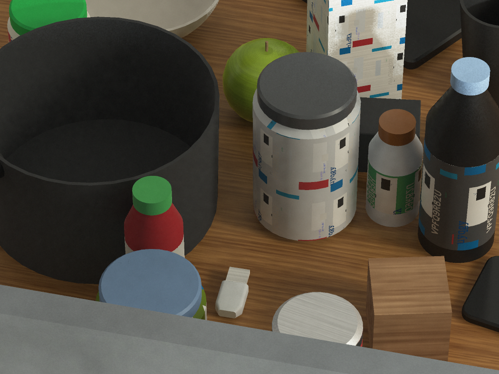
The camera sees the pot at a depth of 6 ft.
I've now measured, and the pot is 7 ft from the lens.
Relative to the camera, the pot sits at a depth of 7 ft.
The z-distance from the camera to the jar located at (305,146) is 6 ft.
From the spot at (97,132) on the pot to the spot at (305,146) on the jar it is 1 ft.
